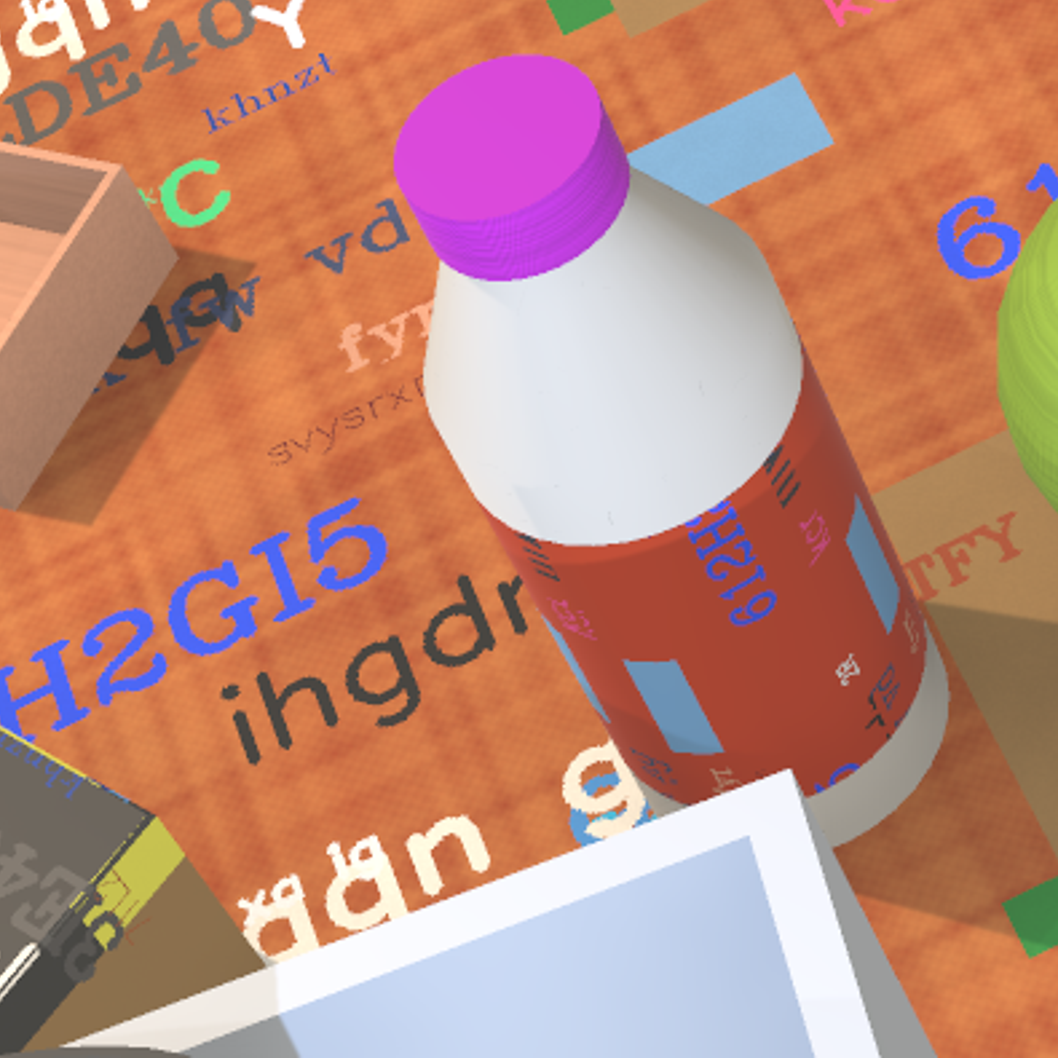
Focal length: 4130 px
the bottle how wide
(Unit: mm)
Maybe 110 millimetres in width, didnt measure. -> About 51 millimetres
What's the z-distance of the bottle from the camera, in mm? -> About 581 millimetres
